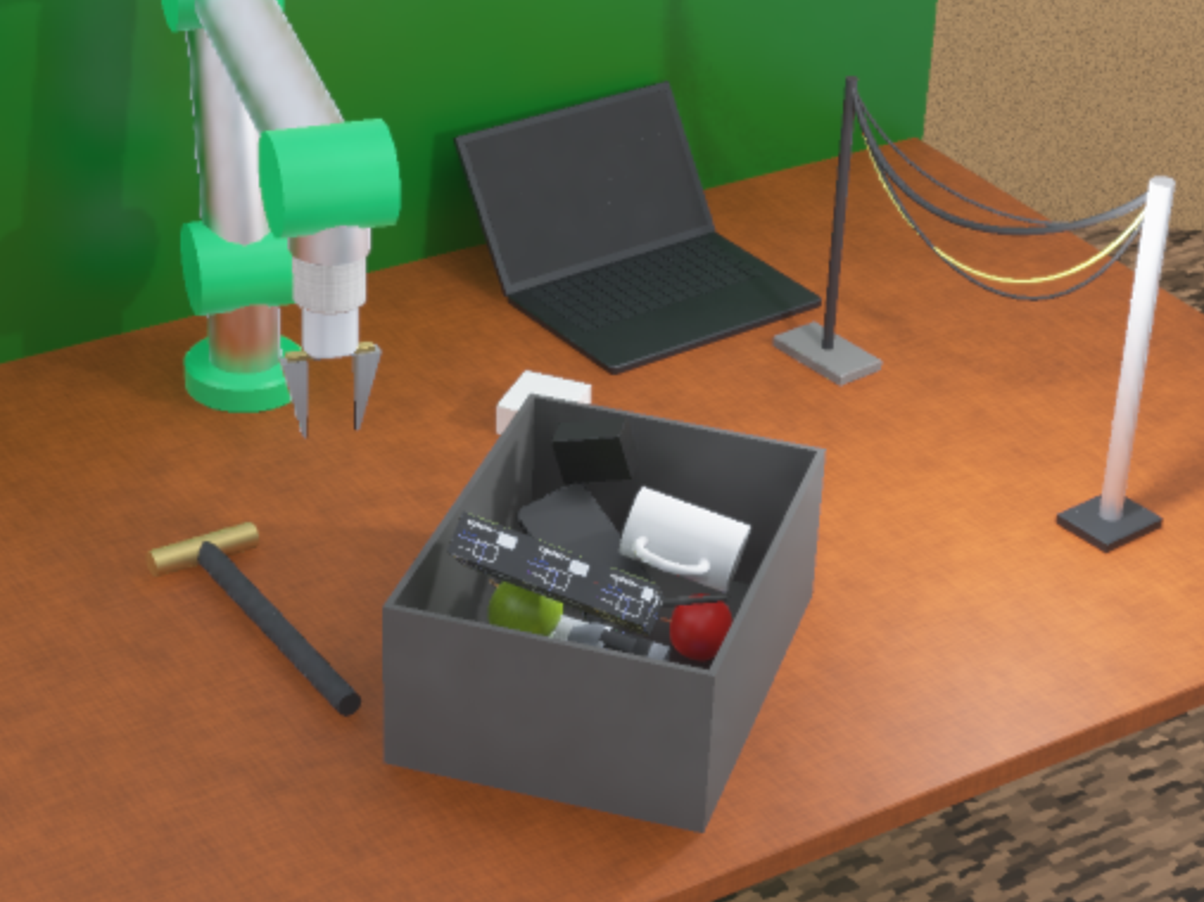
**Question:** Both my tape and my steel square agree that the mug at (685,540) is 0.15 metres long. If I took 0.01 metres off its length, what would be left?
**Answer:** It works out to 0.14 metres.

